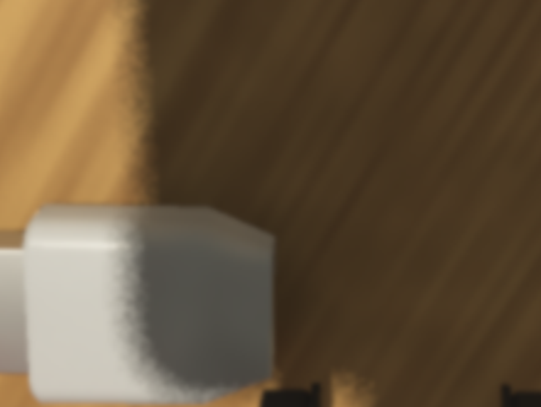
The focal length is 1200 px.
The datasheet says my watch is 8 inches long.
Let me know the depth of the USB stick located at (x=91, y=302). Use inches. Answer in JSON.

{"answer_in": 4.2}

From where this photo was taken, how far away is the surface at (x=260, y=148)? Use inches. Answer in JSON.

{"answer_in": 4.3}

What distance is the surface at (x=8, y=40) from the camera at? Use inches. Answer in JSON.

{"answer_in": 4.2}

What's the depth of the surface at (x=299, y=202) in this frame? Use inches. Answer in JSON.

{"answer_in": 4.4}

